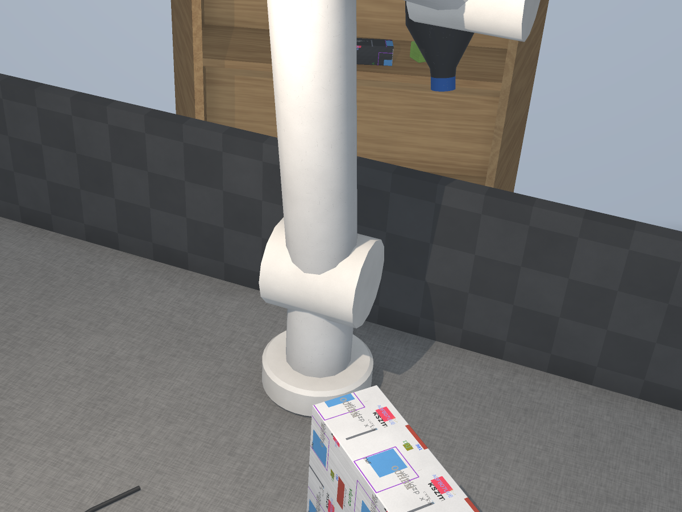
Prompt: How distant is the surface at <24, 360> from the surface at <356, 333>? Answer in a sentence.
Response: I'd say 36.8 centimeters.

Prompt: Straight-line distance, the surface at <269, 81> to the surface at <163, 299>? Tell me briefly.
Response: Looks like 95.5 centimeters.

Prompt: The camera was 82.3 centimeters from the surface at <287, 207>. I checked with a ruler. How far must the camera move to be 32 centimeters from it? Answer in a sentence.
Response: That comes to 50.3 centimeters.

